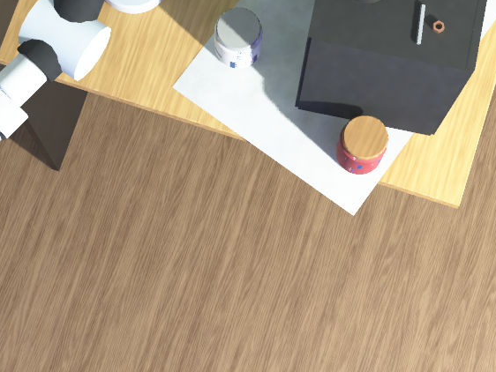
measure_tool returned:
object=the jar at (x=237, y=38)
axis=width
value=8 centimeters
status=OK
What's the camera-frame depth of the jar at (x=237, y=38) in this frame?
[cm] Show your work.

Actual span ≈ 8.0 cm, as given
Opposite edges: (214, 37), (261, 37)
Span in the image = 261 - 214 = 47 px
Focal length ≈ 1290 px
Depth = focal length * actual span / span in the image = 1290 * 8.0 / 47 = 219.6 cm
